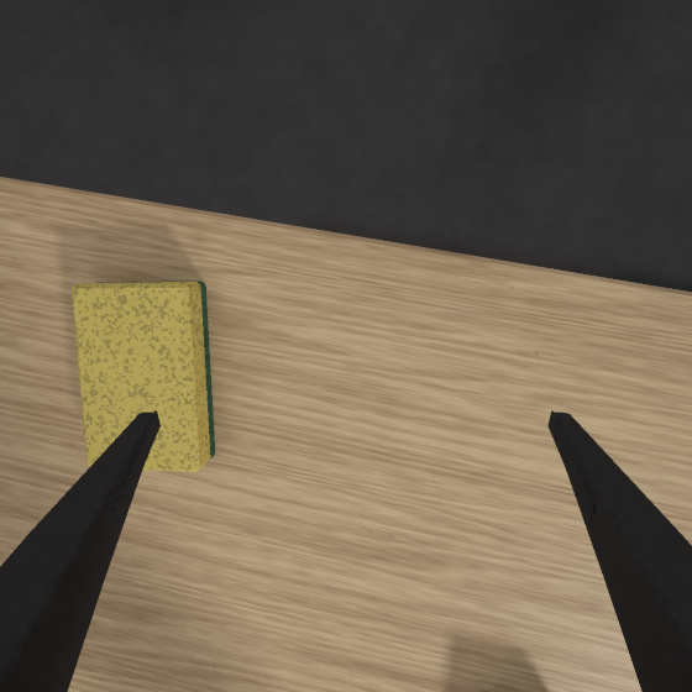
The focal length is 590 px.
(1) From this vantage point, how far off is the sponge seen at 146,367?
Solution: 0.293 meters
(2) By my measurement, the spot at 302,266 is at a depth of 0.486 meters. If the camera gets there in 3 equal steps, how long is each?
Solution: 0.162 meters
